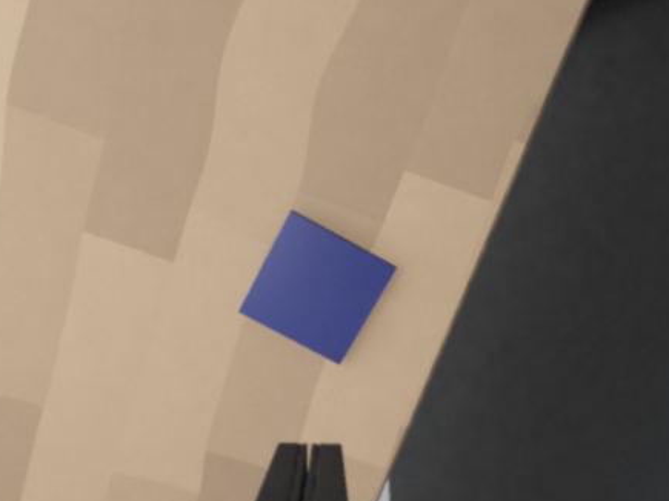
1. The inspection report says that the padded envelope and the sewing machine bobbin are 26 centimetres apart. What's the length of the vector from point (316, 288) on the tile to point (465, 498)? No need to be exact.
Approx. 40 centimetres
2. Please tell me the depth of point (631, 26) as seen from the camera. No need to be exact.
Approx. 55 centimetres
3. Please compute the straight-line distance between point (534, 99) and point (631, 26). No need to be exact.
Approx. 42 centimetres
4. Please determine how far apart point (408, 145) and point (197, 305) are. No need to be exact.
Approx. 12 centimetres
